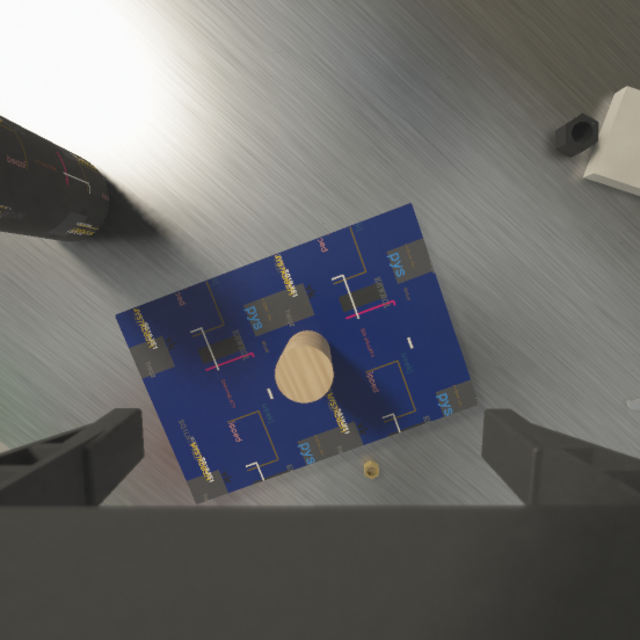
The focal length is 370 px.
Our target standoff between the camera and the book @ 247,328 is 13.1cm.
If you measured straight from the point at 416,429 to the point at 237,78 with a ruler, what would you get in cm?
About 25.1 centimeters.

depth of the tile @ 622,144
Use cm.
The depth is 22.1 centimeters.

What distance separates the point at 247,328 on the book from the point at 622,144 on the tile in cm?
Estimated: 25 centimeters.

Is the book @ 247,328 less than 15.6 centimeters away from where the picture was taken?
no

